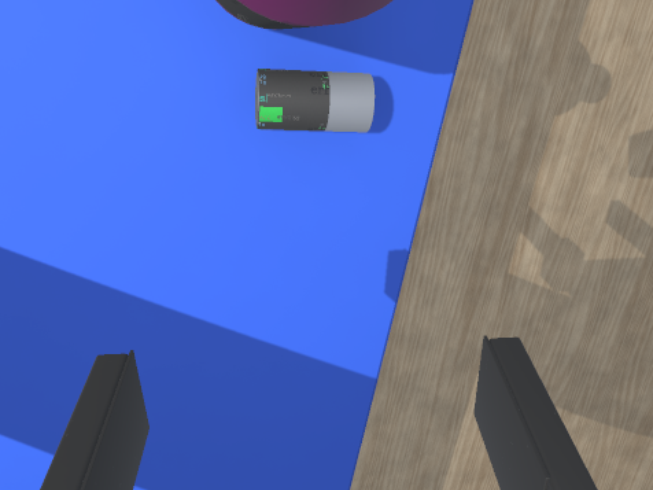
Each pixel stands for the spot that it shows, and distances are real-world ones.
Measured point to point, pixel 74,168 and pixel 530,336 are 106.2 centimetres apart.
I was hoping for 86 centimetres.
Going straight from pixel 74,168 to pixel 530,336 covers 106.2 centimetres.
